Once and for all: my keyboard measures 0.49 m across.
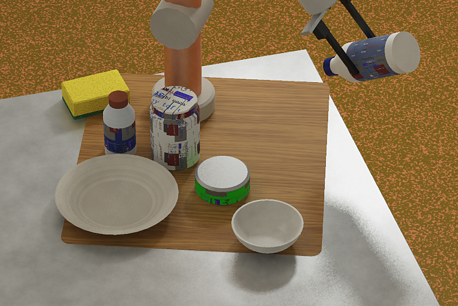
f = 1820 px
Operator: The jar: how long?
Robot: 0.13 m
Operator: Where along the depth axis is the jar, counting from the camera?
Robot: 2.78 m
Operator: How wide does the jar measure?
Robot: 0.07 m
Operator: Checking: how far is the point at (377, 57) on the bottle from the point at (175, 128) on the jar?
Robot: 0.33 m
